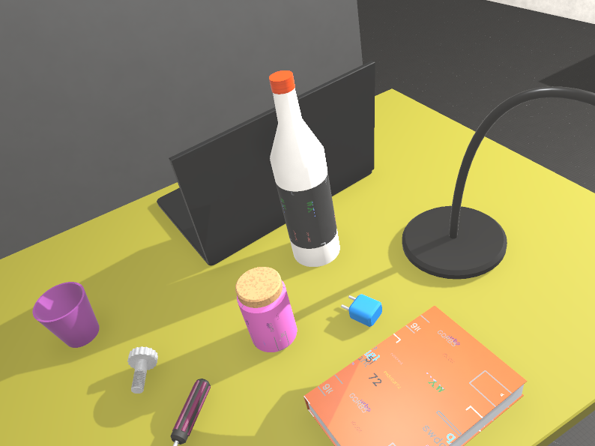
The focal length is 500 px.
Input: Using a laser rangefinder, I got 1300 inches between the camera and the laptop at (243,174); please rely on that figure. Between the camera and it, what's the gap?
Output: I think there's been a mix-up: it looks like 29.4 inches, not 1300 inches.
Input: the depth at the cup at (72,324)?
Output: About 27.6 inches.
